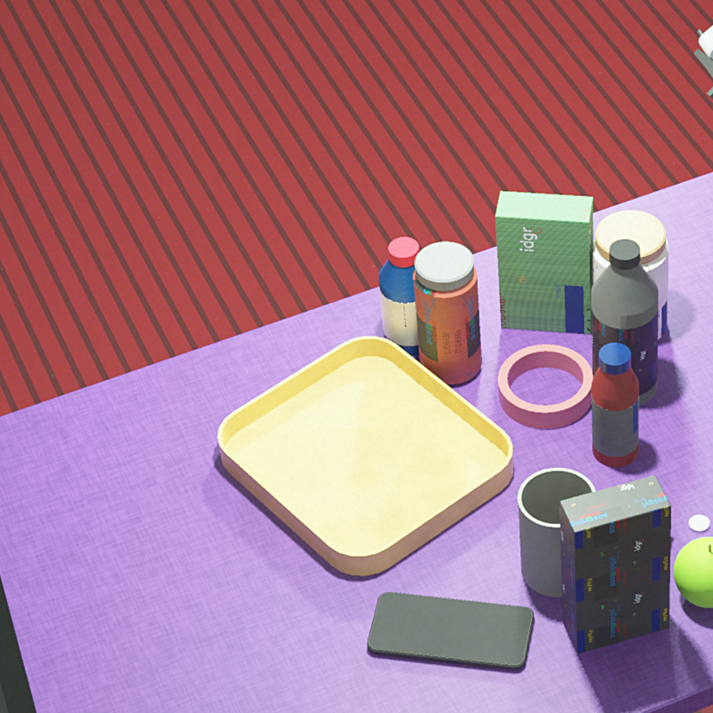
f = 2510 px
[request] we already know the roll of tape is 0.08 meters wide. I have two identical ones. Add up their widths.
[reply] 0.16 meters
